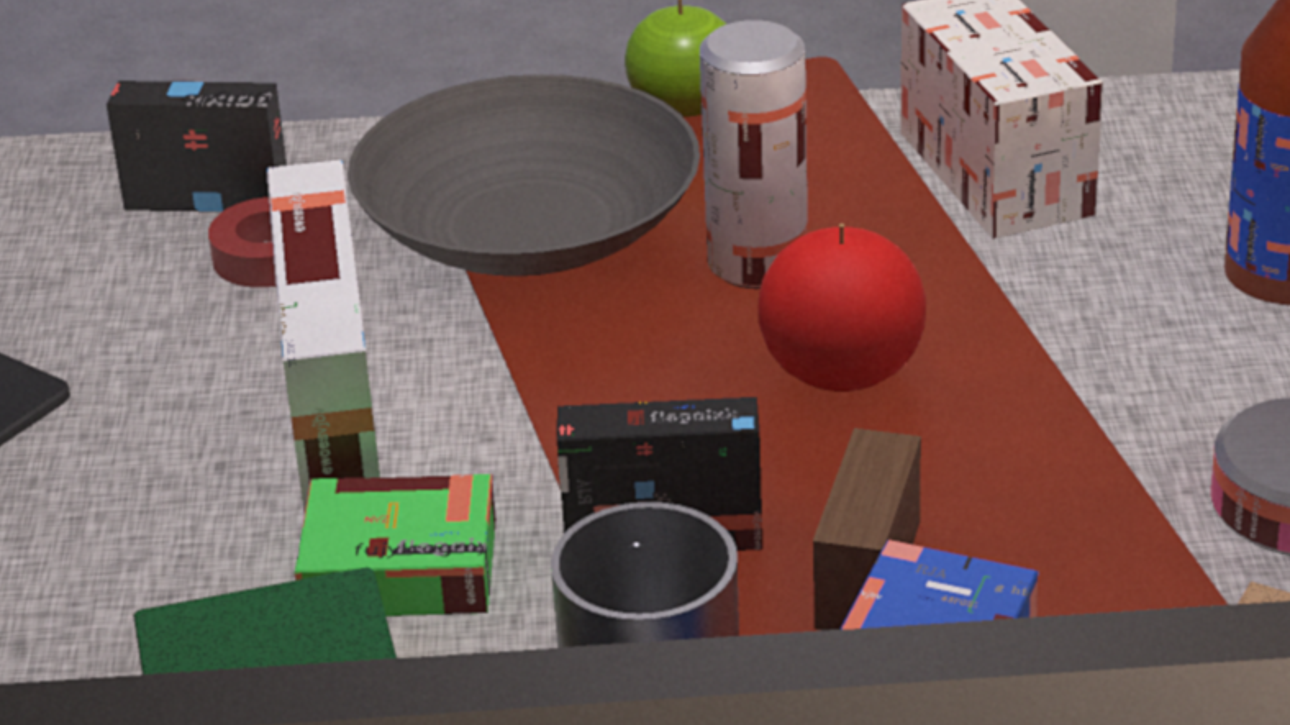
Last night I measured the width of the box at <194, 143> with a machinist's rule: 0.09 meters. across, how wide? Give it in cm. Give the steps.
Real size = 9.0 cm, as given
No estimate is needed, so the answer is 9.0 cm.
